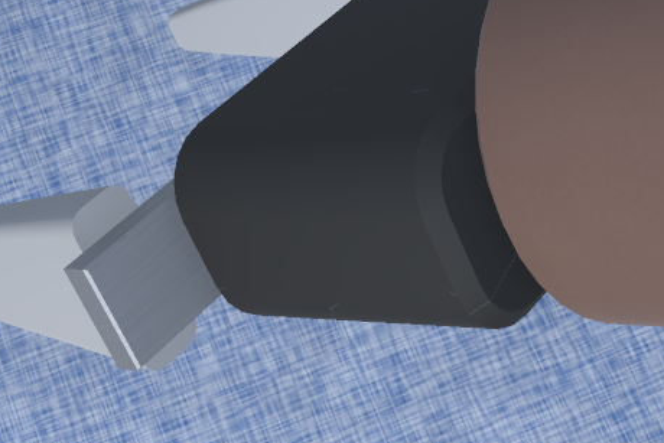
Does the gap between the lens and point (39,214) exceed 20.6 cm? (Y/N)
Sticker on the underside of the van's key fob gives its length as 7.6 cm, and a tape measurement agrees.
Y
